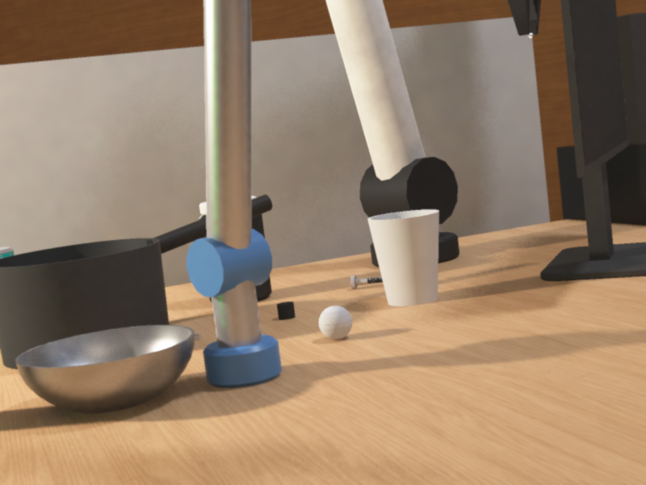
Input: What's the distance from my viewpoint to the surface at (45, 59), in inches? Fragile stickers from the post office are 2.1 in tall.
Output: 186.1 in.
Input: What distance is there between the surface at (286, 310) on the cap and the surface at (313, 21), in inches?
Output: 122.1 in.
